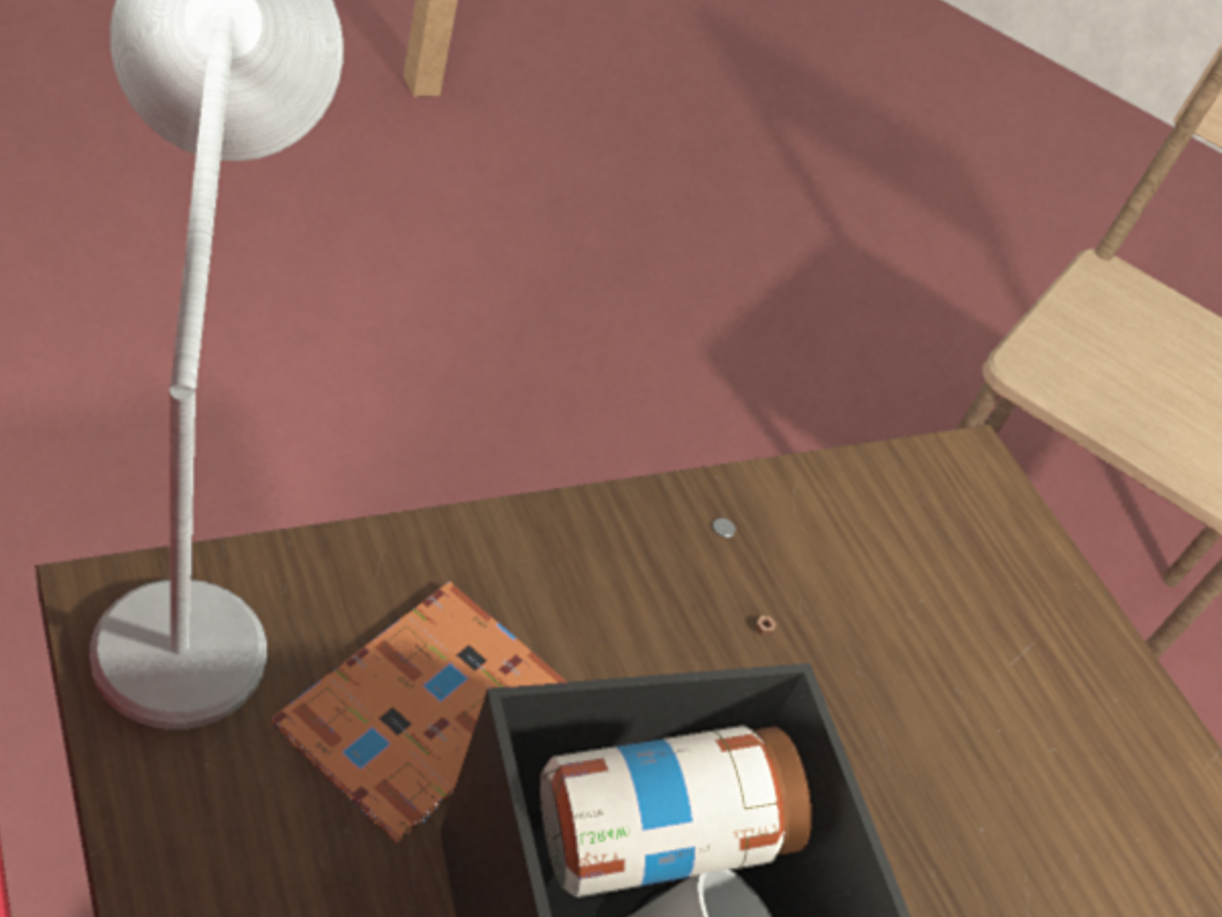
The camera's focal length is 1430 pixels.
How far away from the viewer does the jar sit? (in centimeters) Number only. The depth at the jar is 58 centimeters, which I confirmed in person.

58

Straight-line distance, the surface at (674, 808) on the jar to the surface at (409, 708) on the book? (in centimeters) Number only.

21

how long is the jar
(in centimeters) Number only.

10.9

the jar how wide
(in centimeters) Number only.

5.5

